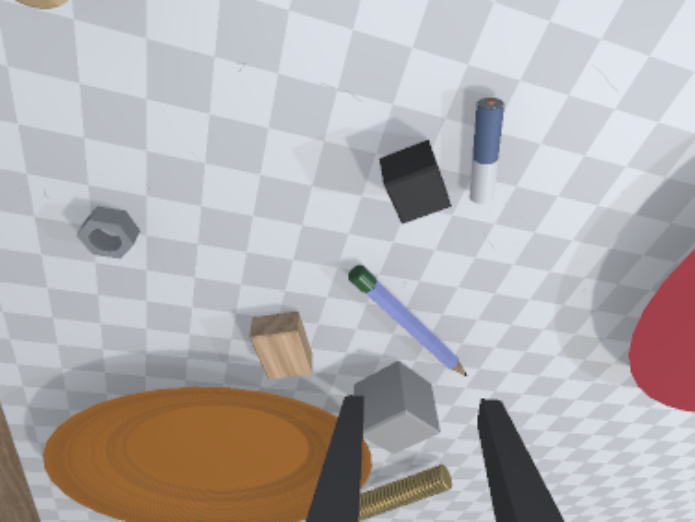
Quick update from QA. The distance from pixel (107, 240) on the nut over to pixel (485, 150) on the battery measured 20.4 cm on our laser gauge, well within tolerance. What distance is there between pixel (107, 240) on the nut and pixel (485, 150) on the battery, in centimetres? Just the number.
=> 20.4
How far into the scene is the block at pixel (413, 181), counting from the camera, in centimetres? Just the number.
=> 22.6
